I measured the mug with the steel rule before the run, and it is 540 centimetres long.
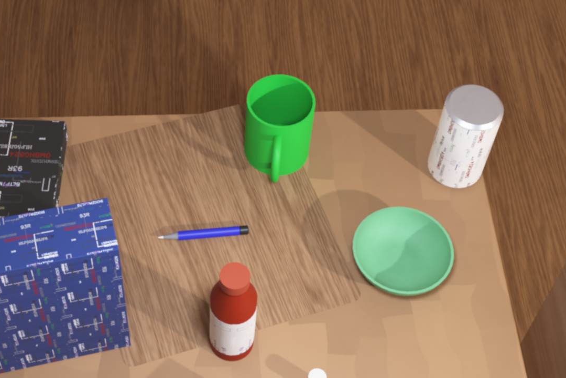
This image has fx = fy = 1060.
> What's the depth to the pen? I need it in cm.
About 121 centimetres
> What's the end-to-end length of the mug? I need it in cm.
I think there's been a mix-up: it looks like 13 centimetres, not 540 centimetres.
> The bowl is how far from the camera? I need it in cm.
About 122 centimetres
